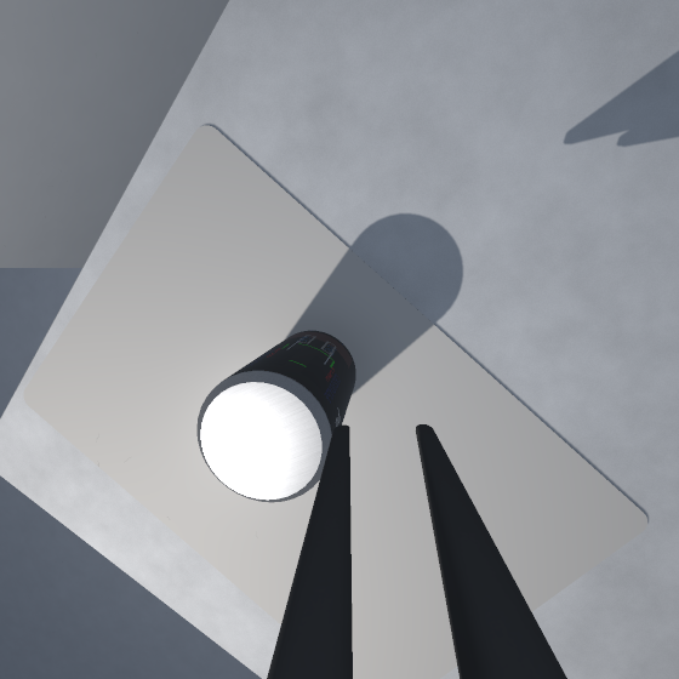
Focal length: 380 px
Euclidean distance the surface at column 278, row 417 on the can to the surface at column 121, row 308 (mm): 210
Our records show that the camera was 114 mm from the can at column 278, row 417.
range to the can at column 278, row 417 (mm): 114
